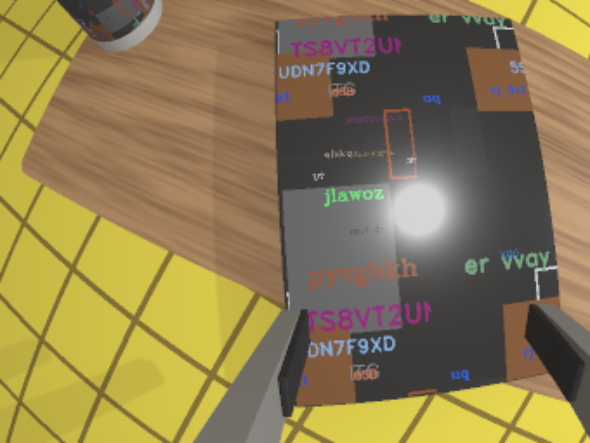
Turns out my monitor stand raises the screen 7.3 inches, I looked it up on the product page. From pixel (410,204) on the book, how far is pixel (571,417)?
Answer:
approximately 7.2 inches
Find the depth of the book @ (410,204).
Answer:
approximately 7.9 inches
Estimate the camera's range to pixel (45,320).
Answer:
approximately 9.8 inches
